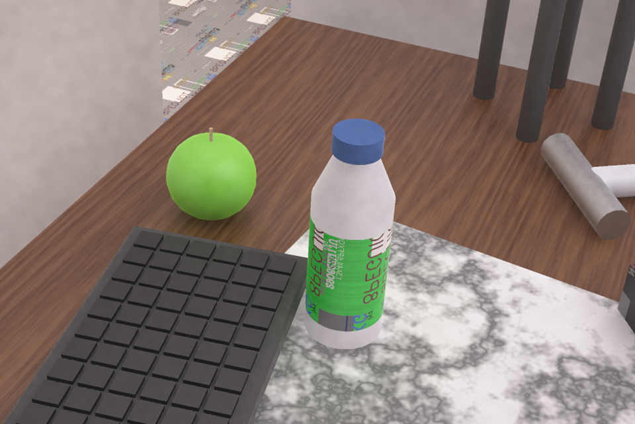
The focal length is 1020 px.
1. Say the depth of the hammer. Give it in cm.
77
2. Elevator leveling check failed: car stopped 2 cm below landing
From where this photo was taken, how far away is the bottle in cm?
59.7
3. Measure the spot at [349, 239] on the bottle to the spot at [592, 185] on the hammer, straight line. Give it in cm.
25.8
